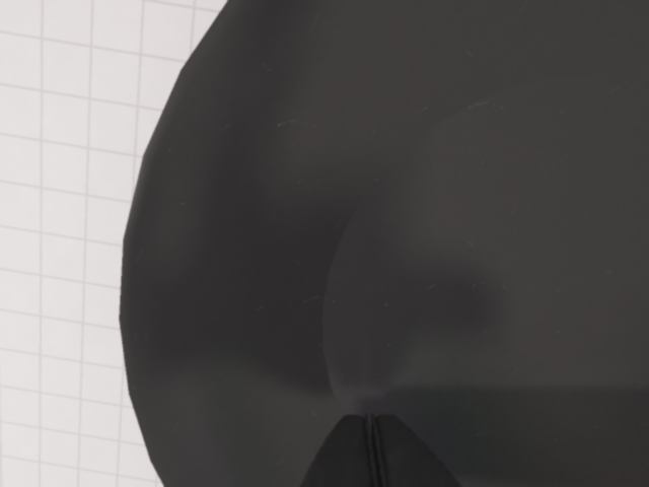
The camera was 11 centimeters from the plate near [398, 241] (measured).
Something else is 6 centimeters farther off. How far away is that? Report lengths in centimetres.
17
